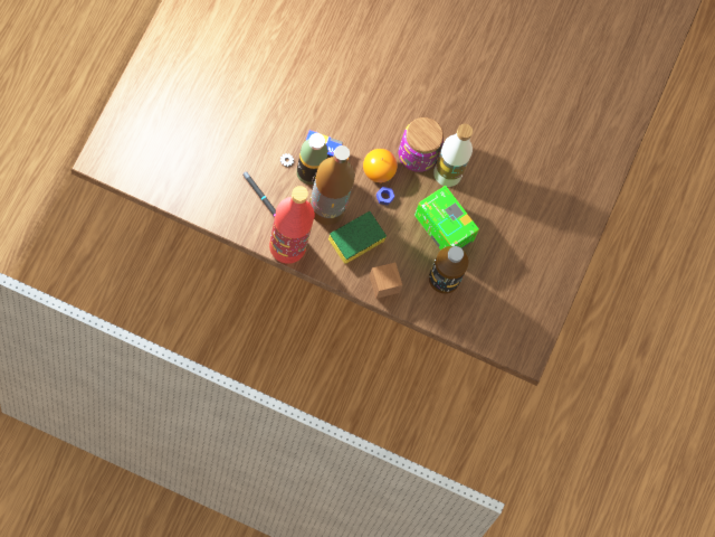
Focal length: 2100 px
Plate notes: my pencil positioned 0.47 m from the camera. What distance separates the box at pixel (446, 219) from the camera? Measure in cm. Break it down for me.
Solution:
Real size ≈ 8.6 cm
Endpoints: (430, 234), (463, 209)
Size in pixels = √((463 - 430)² + (234 - 209)²) = 41 px
Distance = focal length · real size / size in pixels = 2100 · 8.6 / 41 = 440.5 cm
